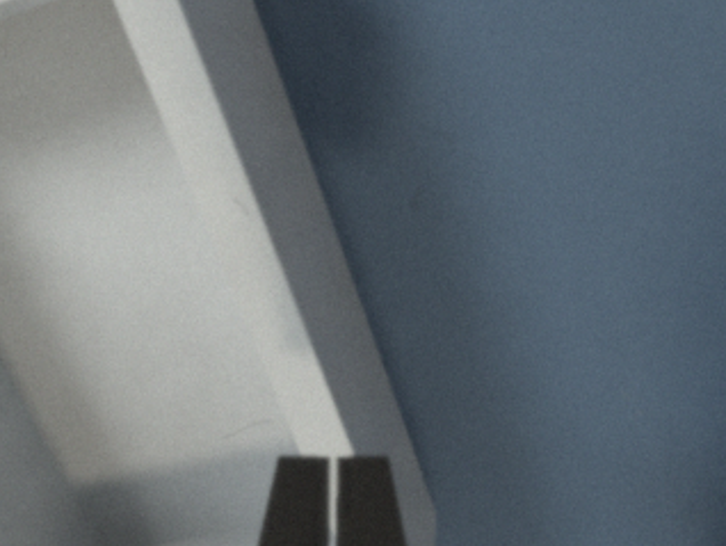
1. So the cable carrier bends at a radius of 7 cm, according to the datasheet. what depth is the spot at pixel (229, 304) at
12 cm
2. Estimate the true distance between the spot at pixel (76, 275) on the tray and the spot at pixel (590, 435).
8.4 cm
